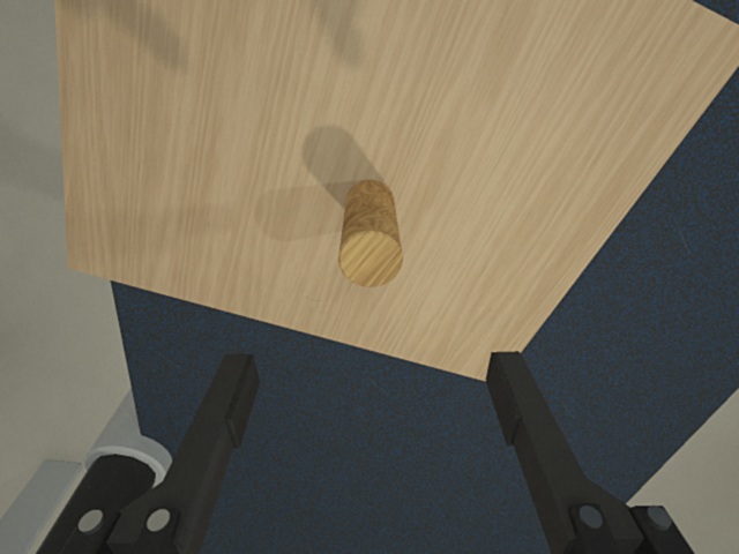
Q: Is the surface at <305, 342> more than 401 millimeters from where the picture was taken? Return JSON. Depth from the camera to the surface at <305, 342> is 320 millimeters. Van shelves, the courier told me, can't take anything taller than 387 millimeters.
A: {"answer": false}
